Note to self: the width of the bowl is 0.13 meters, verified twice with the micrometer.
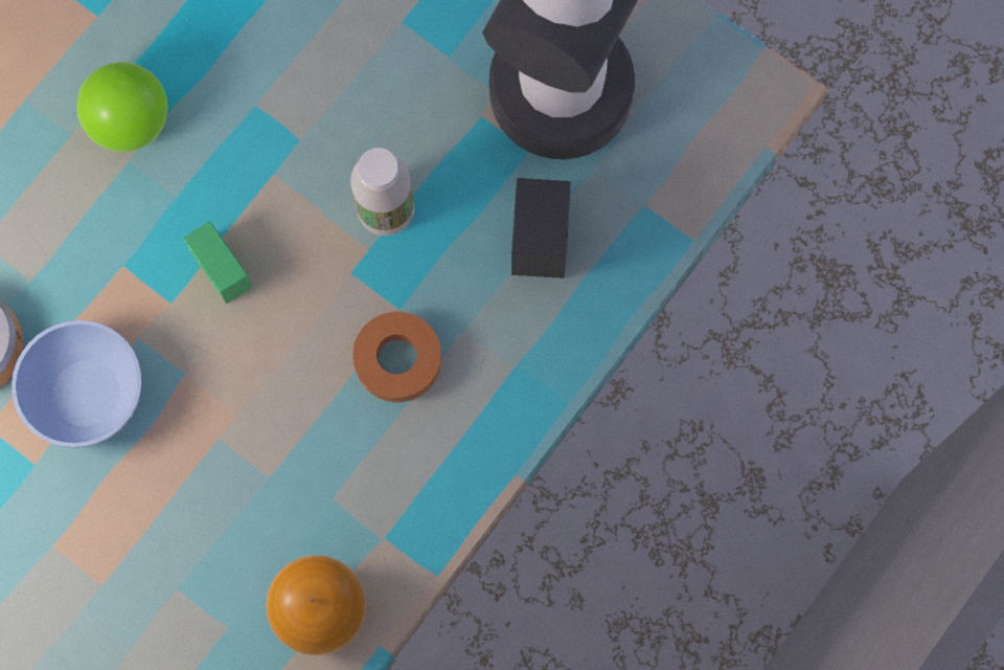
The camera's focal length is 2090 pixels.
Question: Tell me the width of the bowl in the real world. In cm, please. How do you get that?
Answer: True size ≈ 13.0 cm (from the question)
So the width is 13.0 cm.
